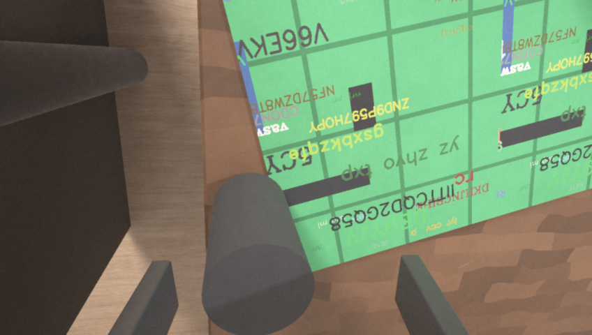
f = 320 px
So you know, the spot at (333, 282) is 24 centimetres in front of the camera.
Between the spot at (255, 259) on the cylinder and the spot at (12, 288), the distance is 52.7 centimetres.
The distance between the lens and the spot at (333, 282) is 24 centimetres.
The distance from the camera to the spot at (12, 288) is 45.2 centimetres.
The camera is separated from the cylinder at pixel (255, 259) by 12.4 centimetres.
